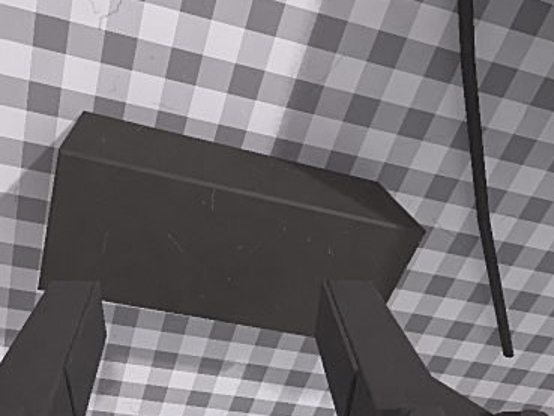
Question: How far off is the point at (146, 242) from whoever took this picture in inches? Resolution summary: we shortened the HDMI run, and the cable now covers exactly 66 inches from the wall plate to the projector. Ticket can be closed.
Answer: Around 4.3 inches

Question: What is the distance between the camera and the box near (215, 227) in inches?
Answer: Around 4.3 inches

